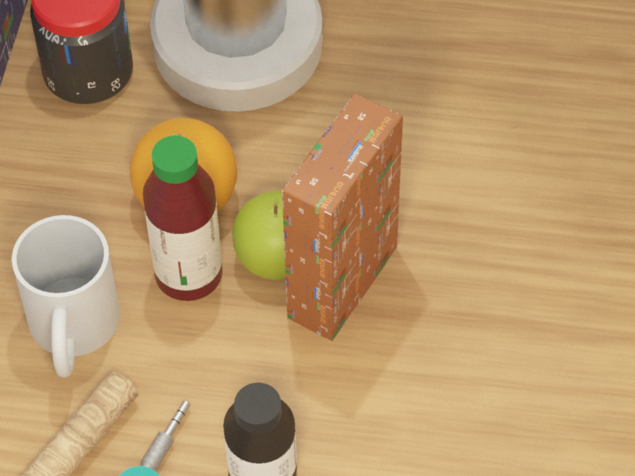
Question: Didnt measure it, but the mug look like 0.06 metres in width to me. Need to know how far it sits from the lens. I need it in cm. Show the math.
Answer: Real size ≈ 6.4 cm
Edge pixels: (23, 305), (114, 283)
Size in the image = √((114 − 23)² + (305 − 283)²) = 94 px
Focal length ≈ 1960 px
Distance = focal length × real size / size in the image = 1960 × 6.4 / 94 = 133.4 cm
